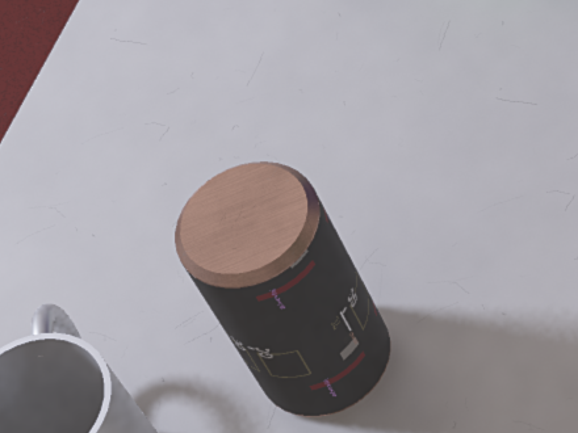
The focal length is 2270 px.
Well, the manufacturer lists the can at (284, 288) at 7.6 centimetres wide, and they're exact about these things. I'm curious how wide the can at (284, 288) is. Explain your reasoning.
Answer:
Physical size = 7.6 cm (as stated)
There's nothing to calculate: the width is 7.6 cm.
